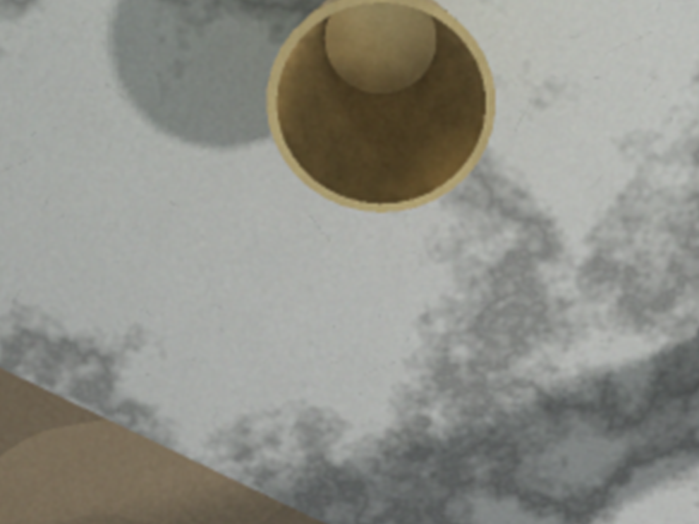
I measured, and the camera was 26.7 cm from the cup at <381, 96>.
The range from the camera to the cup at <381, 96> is 26.7 cm.
